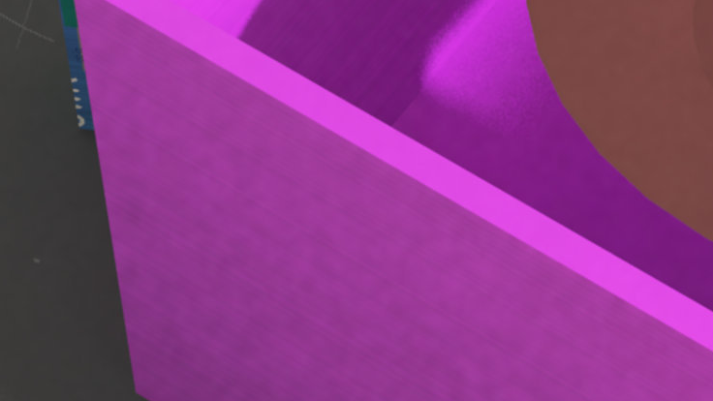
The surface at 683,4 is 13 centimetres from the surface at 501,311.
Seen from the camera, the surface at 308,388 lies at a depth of 123 centimetres.
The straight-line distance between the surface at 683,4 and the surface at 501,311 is 13 centimetres.
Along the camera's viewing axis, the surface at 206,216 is 118 centimetres out.
